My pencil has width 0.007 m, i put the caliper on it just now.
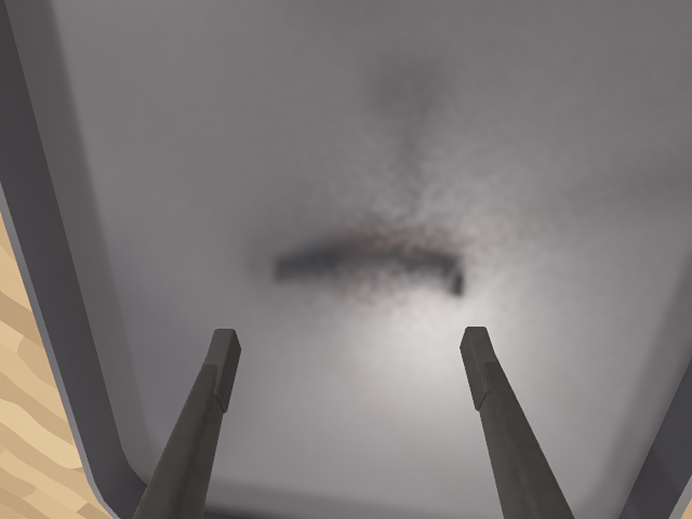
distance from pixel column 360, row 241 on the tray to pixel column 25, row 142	0.12 m
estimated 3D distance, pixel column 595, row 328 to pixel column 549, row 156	0.064 m
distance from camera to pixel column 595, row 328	0.137 m
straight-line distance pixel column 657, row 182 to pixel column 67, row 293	0.212 m
